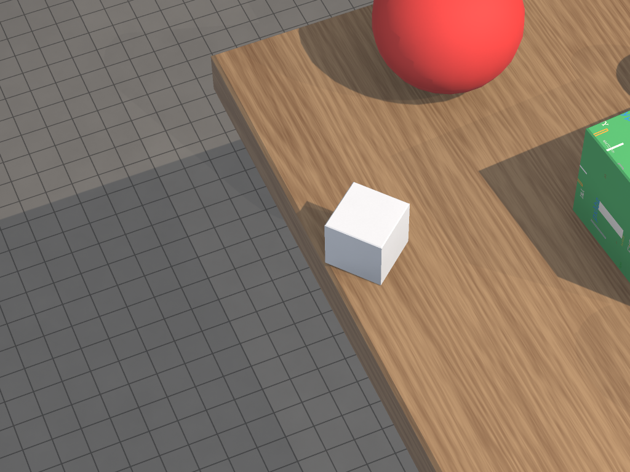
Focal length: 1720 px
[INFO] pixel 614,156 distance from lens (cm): 80
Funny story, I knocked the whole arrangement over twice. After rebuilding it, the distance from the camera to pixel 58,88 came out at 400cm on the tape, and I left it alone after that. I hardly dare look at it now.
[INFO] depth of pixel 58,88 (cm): 400
